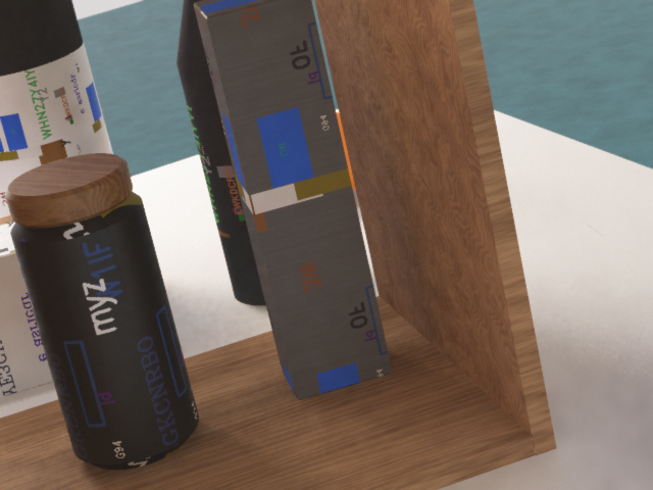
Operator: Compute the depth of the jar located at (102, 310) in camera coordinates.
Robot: It's 78 centimeters away.
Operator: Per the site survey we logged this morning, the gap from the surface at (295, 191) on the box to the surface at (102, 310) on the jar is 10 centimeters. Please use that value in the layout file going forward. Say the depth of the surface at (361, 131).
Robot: 85 centimeters from the camera.
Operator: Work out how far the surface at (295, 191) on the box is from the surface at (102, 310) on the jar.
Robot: It comes to 10 centimeters.
